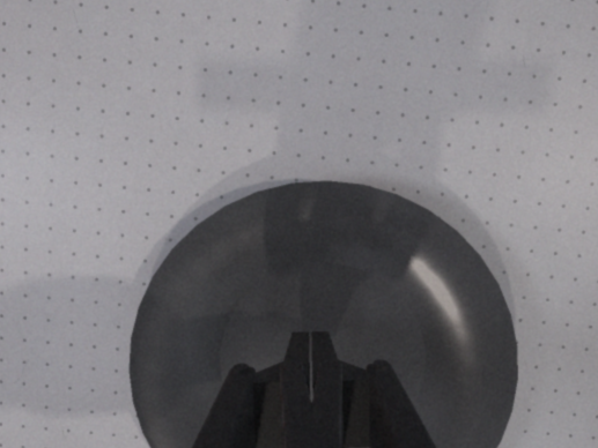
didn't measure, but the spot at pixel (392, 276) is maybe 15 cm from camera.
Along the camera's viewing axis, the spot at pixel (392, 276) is 18 cm out.
